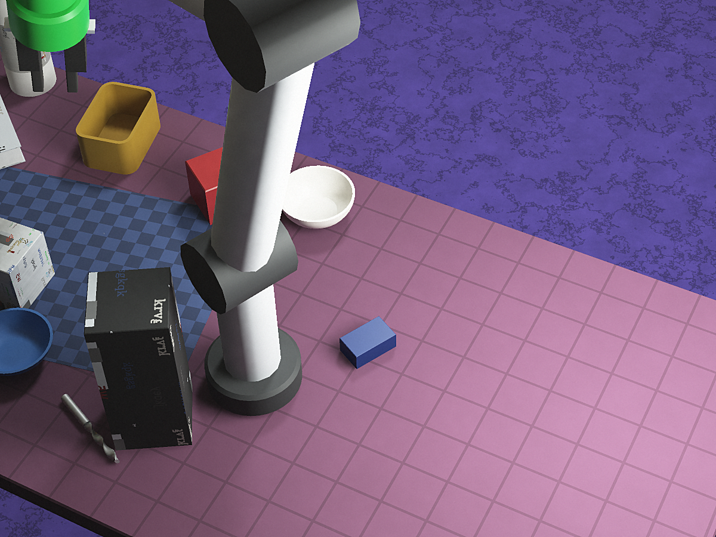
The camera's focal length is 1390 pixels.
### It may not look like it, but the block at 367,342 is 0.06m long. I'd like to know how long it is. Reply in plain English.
The longest visible dimension of the block at 367,342 is 0.06m.

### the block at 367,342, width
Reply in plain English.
Width-wise, the block at 367,342 comes in at 0.04m.

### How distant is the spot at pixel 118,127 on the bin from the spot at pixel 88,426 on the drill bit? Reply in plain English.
The straight-line distance between the spot at pixel 88,426 on the drill bit and the spot at pixel 118,127 on the bin is 0.48m.

